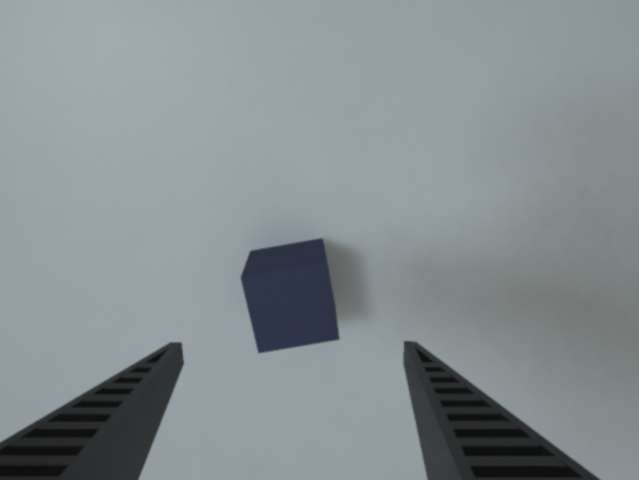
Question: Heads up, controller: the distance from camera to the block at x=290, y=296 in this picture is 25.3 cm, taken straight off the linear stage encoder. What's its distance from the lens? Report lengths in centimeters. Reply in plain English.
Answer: It's 25.3 cm away.

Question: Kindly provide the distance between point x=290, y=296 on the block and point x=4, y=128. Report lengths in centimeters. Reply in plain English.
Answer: I get 18.2 cm.

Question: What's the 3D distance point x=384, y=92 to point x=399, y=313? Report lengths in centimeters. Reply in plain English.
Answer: It comes to 13.2 cm.

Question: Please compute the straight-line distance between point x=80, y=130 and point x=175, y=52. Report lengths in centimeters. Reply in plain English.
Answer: 6.8 cm

